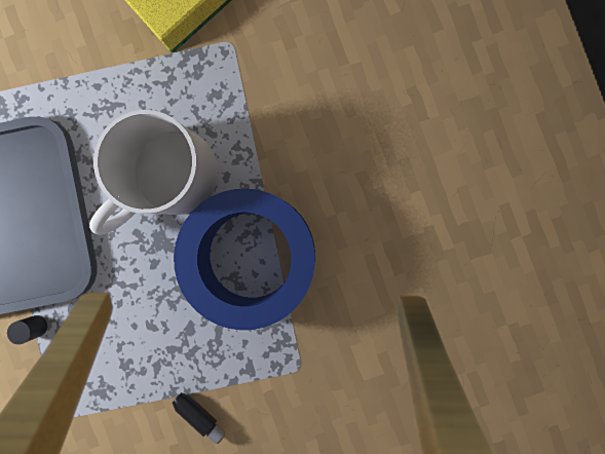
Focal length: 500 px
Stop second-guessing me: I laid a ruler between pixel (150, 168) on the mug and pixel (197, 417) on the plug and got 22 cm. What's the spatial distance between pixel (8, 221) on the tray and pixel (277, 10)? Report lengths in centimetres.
~30.5 centimetres

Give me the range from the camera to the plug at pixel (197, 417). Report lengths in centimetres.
~43.3 centimetres

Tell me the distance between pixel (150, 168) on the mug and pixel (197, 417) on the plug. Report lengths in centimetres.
22 centimetres

